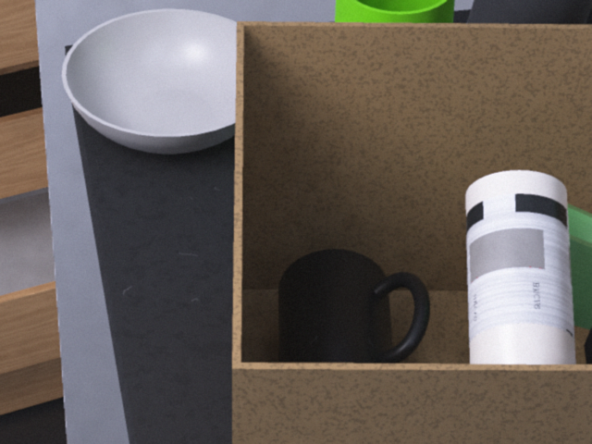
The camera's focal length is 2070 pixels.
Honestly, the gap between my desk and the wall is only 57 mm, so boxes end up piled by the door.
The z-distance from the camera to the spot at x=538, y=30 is 1261 mm.
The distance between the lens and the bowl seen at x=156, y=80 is 1570 mm.
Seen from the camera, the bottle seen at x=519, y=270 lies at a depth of 1152 mm.
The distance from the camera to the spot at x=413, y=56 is 1273 mm.
